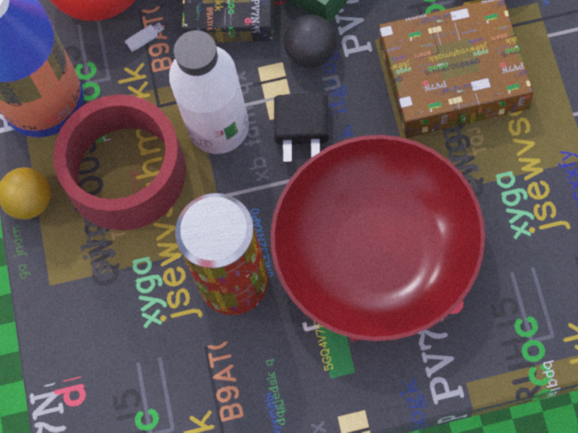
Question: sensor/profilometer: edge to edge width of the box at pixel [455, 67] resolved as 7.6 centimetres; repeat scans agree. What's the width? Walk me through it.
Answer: True size ≈ 7.6 cm (given)
So the width is 7.6 cm.
